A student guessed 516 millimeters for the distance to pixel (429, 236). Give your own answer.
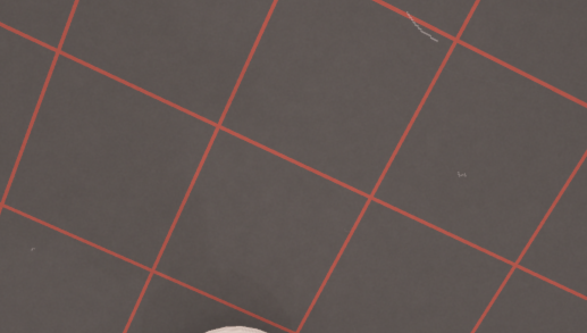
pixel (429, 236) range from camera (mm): 153
